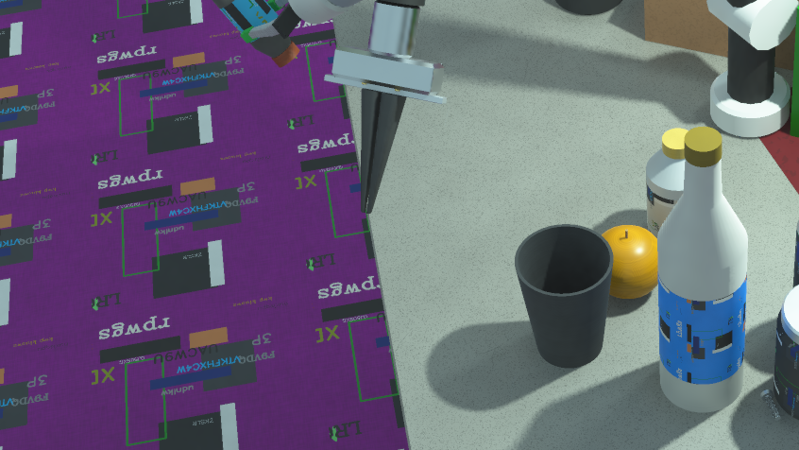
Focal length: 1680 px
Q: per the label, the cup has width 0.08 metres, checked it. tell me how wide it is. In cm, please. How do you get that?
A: Real span: about 8.0 cm (as stated)
There's nothing to calculate: the width is 8.0 cm.
